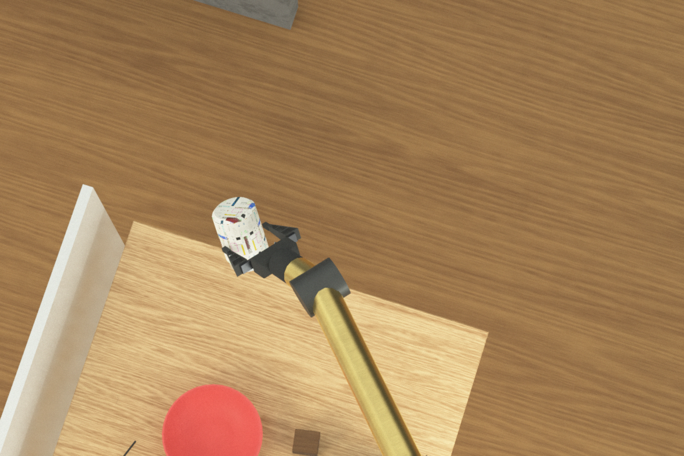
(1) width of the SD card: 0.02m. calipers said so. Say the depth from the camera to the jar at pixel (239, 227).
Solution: 3.63m
